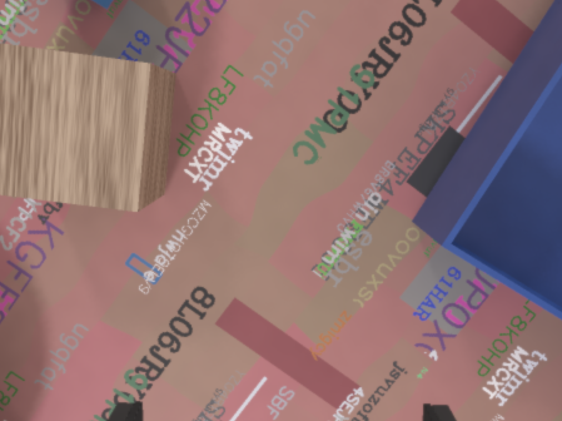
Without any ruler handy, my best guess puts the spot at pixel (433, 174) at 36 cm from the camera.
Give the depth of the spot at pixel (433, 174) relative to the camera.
25.8 cm
